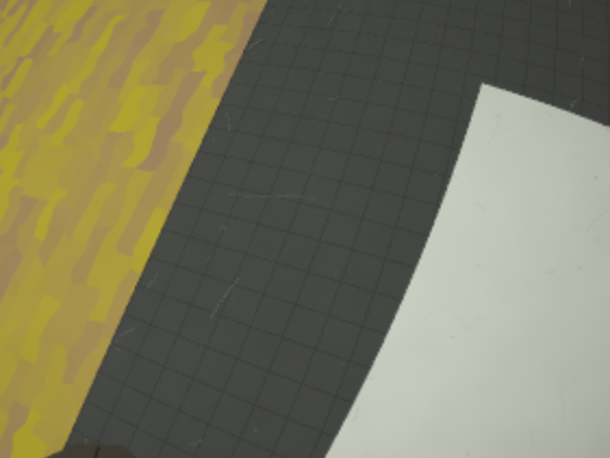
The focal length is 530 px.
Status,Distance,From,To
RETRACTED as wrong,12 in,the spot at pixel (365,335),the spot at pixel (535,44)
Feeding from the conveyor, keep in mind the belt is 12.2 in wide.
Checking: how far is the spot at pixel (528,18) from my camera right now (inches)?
Approximately 9.8 in
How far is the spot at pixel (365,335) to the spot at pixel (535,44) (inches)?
Approximately 6.5 in
